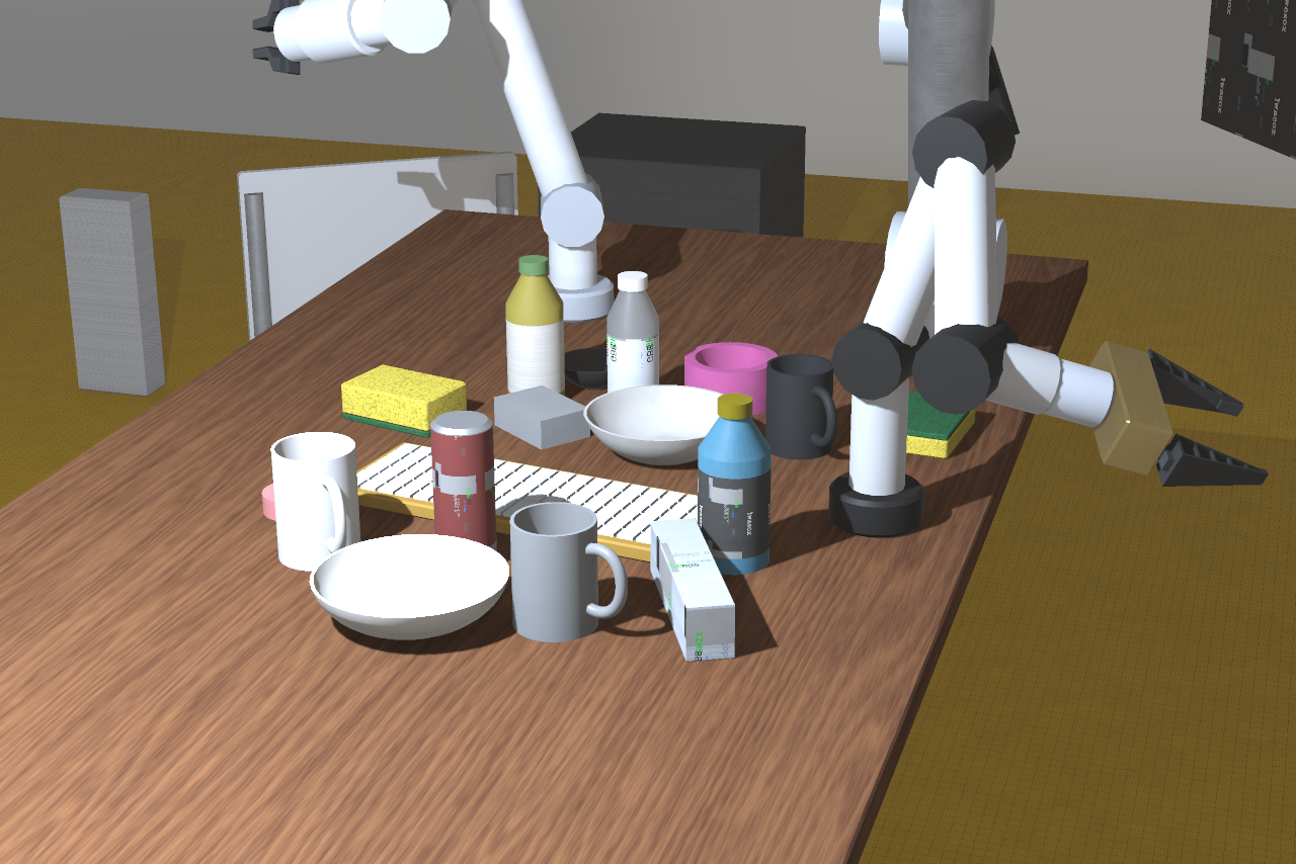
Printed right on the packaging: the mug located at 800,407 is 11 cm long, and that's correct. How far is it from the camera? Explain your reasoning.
Real span ≈ 11.0 cm (given)
Edges: (801, 354), (801, 458)
Span in pixels = 458 − 354 = 104 px
Focal length ≈ 2160 px
Distance from the camera = focal length × real span / span in pixels = 2160 × 11.0 / 104 = 228.5 cm
